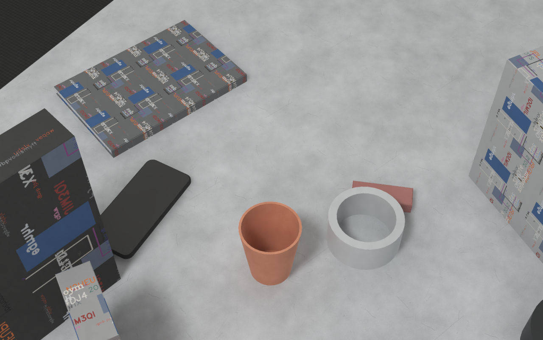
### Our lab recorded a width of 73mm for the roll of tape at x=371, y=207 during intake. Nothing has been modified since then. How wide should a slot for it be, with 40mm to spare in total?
Going by the figure you gave, it's 113mm.

